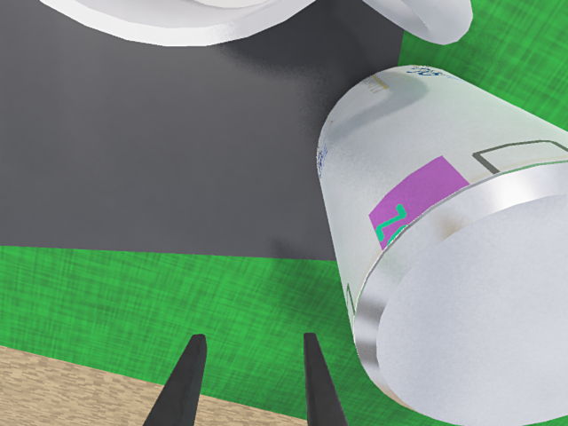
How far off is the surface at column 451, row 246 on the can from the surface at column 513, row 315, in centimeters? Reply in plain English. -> Taking depth into account, the surface at column 451, row 246 on the can and the surface at column 513, row 315 are 2.4cm apart.
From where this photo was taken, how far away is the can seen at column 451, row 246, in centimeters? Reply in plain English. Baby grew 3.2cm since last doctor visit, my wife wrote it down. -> The can seen at column 451, row 246 has a depth from the camera of 7.5cm.
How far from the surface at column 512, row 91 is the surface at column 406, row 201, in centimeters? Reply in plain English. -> From the surface at column 406, row 201 to the surface at column 512, row 91 it is 12.3cm.
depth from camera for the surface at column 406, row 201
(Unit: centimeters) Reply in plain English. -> The surface at column 406, row 201 has a depth from the camera of 8.4cm.
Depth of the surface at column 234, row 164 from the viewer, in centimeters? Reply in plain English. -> The depth of the surface at column 234, row 164 is 18.4cm.
